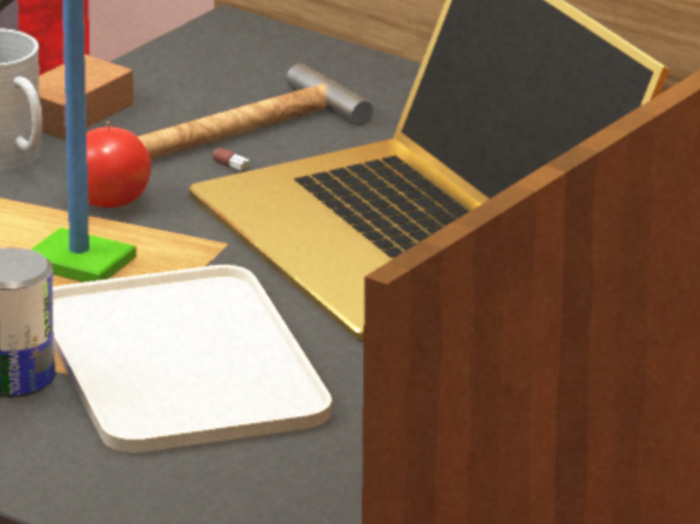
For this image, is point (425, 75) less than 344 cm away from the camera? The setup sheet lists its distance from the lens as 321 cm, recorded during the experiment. Yes.
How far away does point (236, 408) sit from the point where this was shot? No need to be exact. 283 cm.
